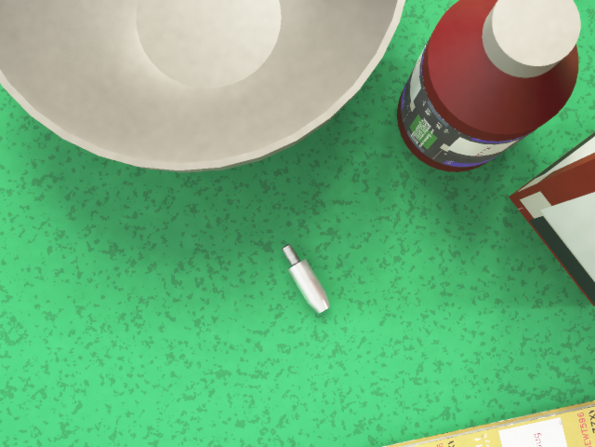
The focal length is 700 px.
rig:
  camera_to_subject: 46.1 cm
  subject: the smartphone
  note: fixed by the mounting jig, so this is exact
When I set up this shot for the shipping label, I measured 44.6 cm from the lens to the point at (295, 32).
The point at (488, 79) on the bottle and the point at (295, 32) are 16.6 cm apart.
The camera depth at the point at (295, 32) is 44.6 cm.
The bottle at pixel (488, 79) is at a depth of 31.7 cm.
